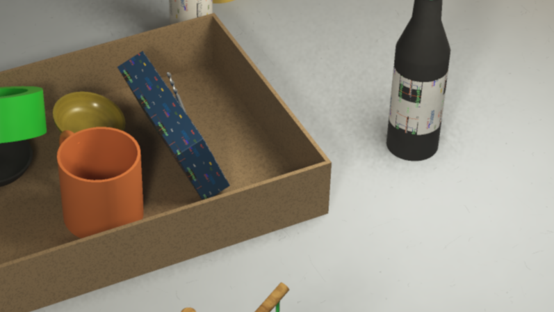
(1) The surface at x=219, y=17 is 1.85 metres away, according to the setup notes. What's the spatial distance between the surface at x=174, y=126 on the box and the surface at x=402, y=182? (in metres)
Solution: 0.27 metres.
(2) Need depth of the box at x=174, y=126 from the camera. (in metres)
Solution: 1.55 metres.
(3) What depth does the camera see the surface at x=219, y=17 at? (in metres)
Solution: 1.85 metres.
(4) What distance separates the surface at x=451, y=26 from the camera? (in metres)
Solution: 1.84 metres.
